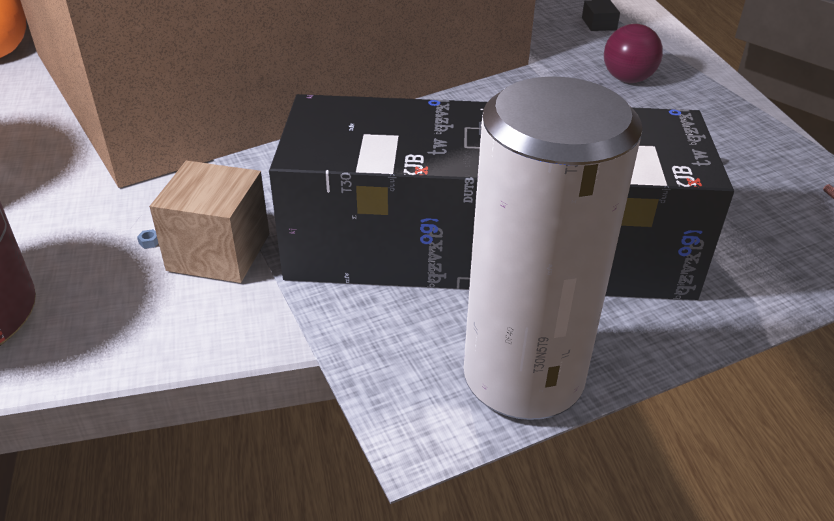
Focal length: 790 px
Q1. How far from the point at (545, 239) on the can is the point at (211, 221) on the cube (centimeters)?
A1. 17.6cm

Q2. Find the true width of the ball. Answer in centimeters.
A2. 3.8cm

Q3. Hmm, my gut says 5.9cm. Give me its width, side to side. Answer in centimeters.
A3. 3.8cm

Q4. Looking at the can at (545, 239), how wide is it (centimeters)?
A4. 5cm

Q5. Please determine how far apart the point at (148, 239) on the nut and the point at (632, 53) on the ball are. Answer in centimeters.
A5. 33.5cm

